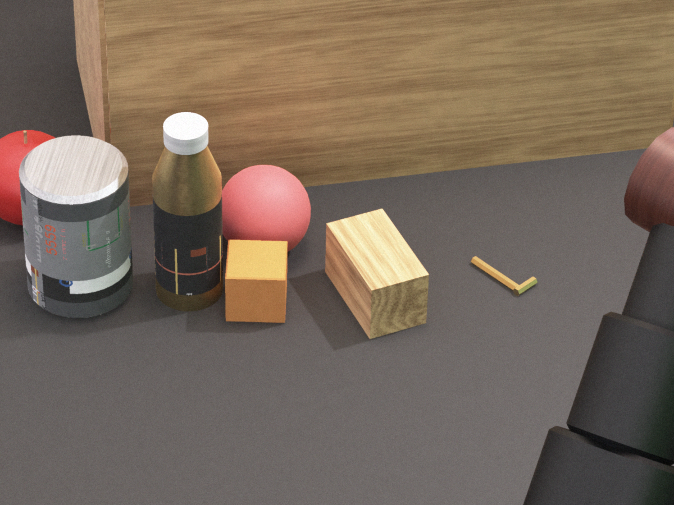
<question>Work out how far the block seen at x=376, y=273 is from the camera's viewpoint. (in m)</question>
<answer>About 1.76 m</answer>
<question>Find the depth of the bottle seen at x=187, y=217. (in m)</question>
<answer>About 1.73 m</answer>
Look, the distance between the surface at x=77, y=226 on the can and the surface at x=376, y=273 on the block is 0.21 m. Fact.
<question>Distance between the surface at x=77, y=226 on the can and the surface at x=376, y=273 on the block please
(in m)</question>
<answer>0.21 m</answer>
